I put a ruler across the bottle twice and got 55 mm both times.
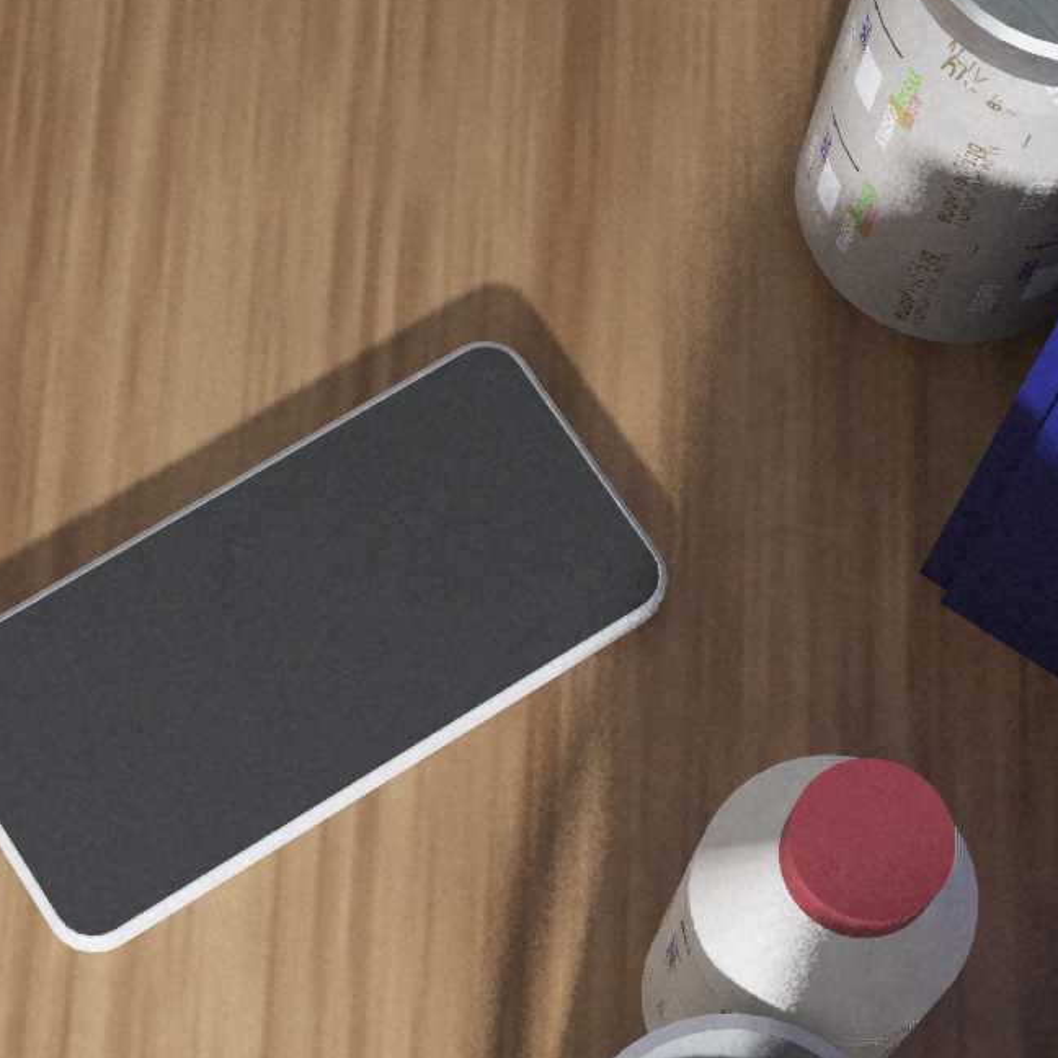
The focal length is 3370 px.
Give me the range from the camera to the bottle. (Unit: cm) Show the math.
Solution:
Real span: about 5.5 cm (your figure)
Edges: (683, 879), (973, 938)
Apparent span = sqrt((973 - 683)^2 + (938 - 879)^2) = 296 px
Depth = focal length * real span / apparent span = 3370 * 5.5 / 296 = 62.6 cm
